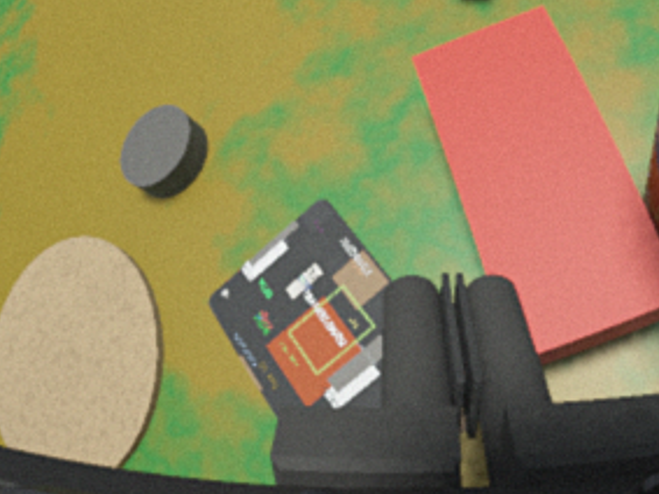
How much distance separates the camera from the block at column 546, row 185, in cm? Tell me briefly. The camera is 13.7 cm from the block at column 546, row 185.
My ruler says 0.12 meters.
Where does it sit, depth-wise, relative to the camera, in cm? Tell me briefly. Depth: 12 cm.
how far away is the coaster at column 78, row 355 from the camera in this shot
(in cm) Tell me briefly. 18.6 cm.
